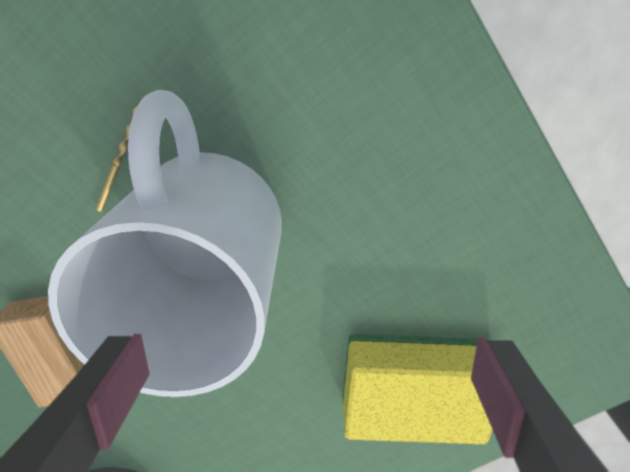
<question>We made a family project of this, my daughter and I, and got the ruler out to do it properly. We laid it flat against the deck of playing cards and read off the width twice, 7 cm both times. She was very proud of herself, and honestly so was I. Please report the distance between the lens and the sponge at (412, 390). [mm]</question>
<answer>249 mm</answer>
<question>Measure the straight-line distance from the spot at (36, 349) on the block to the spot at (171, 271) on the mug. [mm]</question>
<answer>92 mm</answer>
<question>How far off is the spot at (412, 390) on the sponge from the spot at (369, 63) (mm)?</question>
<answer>182 mm</answer>
